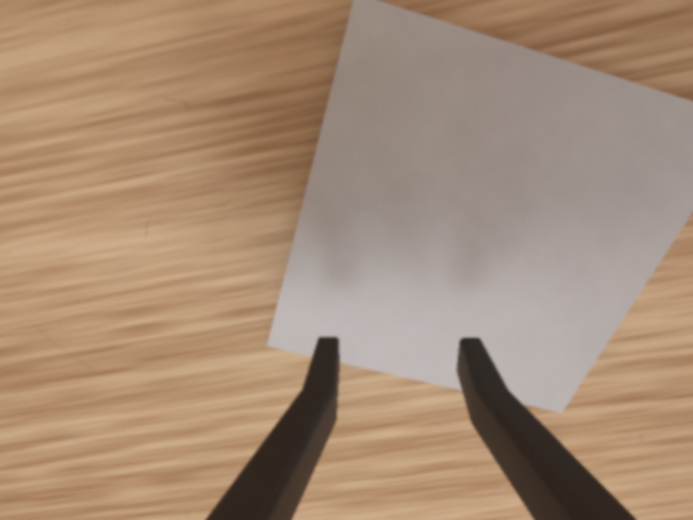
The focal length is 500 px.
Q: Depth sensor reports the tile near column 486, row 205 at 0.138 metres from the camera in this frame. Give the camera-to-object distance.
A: Depth: 0.138 metres.
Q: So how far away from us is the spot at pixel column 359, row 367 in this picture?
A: The depth is 0.17 metres.
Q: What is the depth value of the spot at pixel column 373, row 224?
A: The camera is 0.141 metres from the spot at pixel column 373, row 224.
